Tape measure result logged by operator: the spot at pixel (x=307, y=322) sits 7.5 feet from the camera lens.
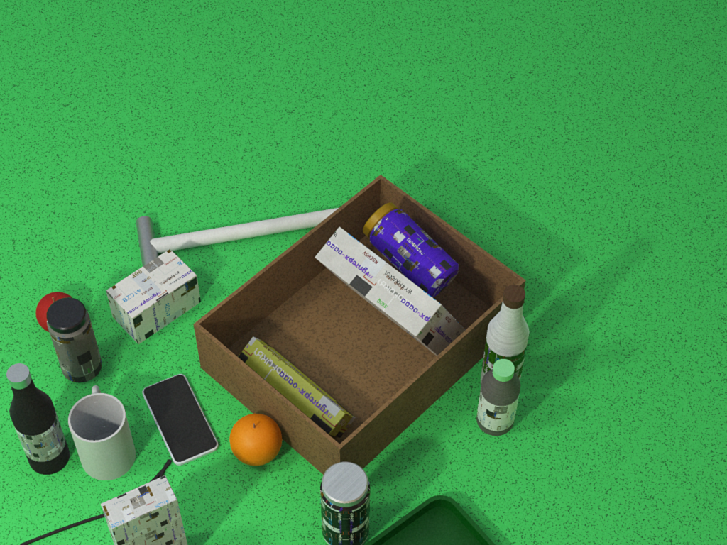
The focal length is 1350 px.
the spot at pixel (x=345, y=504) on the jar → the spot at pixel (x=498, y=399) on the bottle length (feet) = 1
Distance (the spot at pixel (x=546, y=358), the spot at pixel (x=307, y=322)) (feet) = 1.3
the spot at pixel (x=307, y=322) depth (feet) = 7.5
